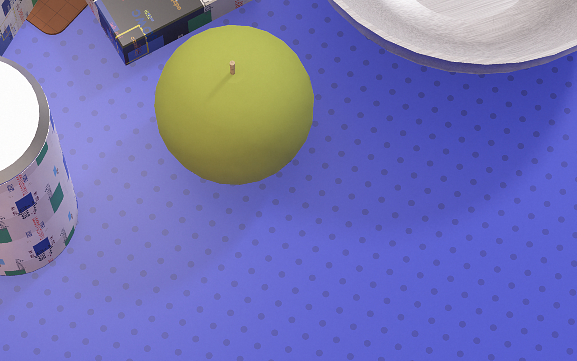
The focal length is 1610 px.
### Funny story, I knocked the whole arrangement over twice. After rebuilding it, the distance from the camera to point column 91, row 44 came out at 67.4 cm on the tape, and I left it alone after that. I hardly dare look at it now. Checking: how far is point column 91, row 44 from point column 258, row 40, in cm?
From point column 91, row 44 to point column 258, row 40 it is 9.2 cm.

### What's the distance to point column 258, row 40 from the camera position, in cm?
The camera sees point column 258, row 40 at a depth of 61.6 cm.

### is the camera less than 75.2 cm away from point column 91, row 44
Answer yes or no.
yes

